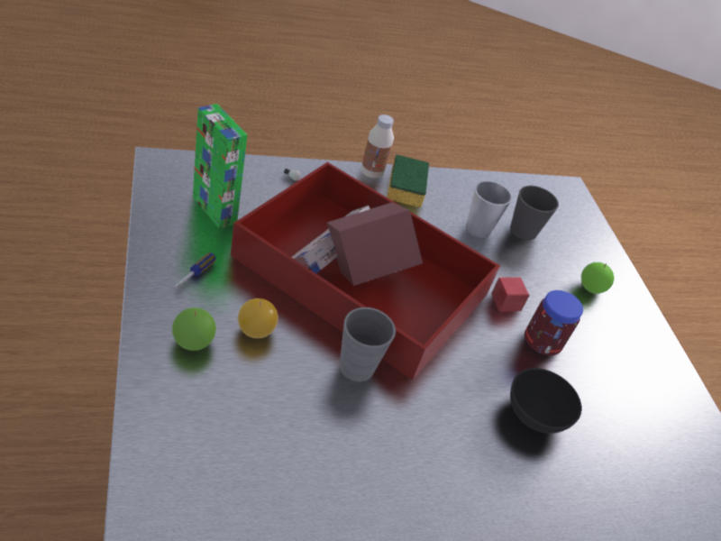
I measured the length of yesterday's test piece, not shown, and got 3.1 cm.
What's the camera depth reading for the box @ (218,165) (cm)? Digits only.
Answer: 121.9
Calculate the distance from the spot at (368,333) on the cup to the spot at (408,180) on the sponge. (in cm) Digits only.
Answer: 43.6
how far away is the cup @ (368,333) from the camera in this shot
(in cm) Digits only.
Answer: 112.4
